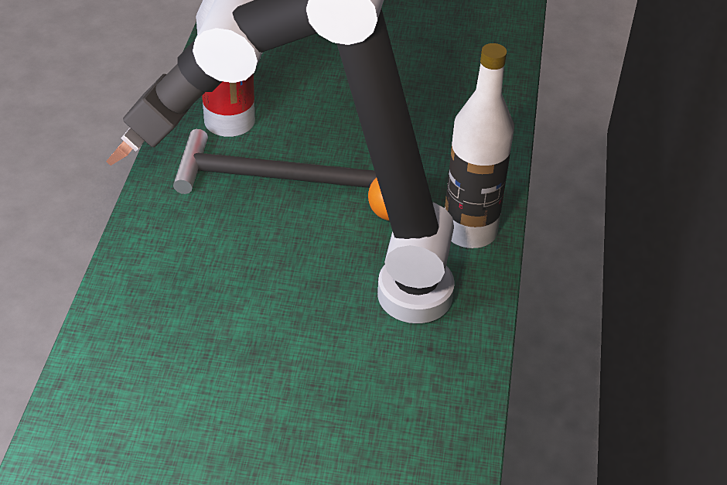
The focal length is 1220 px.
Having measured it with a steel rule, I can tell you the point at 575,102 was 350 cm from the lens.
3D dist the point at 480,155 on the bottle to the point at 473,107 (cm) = 7
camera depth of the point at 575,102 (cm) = 350
